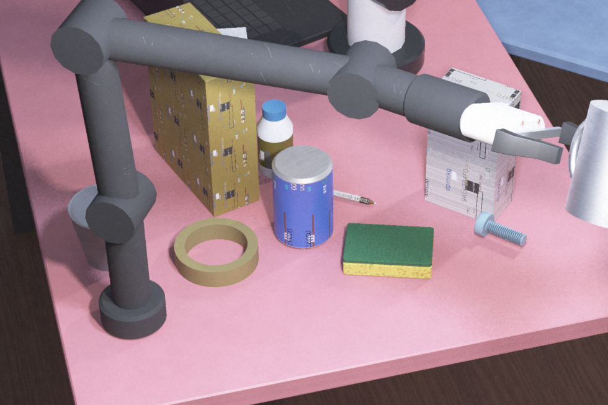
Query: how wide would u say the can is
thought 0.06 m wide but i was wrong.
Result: 0.07 m
